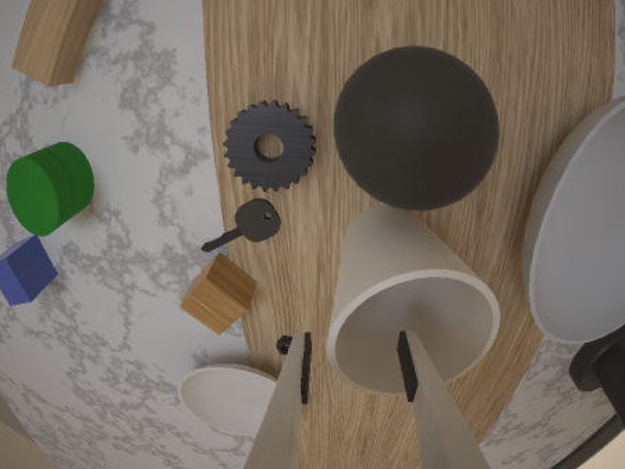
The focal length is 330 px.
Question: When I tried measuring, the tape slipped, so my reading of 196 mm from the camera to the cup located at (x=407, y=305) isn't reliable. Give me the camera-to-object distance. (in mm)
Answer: 168 mm.

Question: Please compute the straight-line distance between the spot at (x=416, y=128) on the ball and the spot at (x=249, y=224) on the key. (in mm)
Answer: 111 mm.

